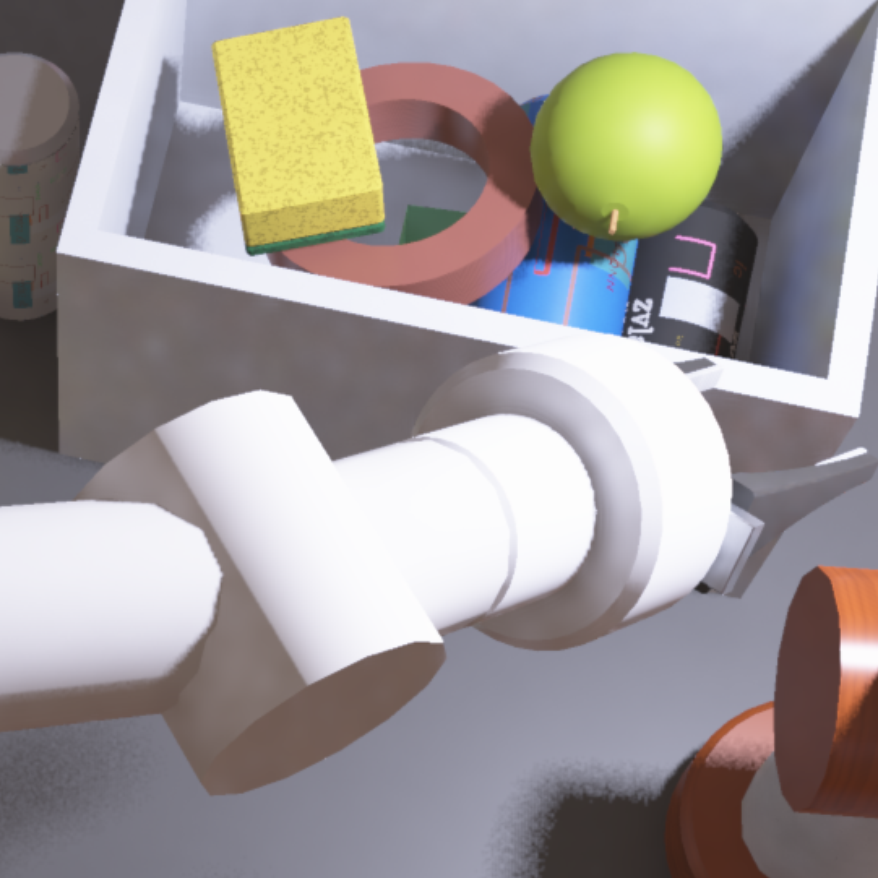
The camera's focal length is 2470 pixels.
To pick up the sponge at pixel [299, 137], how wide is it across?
5.5 centimeters.
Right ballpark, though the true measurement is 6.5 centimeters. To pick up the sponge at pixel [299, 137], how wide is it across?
6.5 centimeters.
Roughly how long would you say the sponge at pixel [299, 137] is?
10.7 centimeters.
